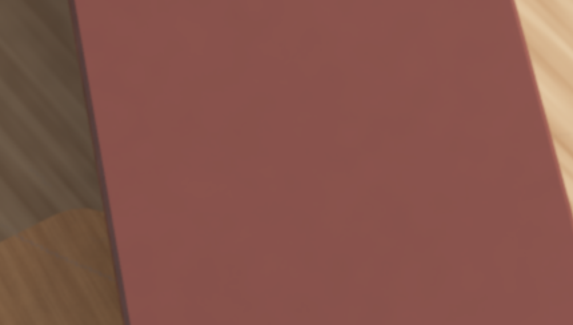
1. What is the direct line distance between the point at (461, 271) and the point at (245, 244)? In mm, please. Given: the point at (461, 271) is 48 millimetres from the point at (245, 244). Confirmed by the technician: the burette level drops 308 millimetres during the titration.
48 millimetres.
